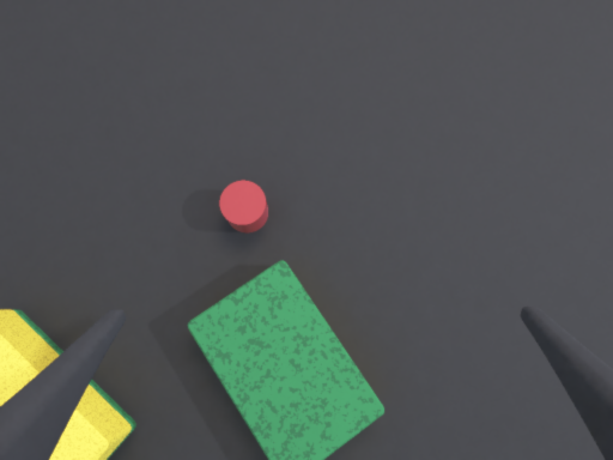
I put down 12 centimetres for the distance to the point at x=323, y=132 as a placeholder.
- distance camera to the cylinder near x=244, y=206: 23.6 centimetres.
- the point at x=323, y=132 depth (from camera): 27.2 centimetres.
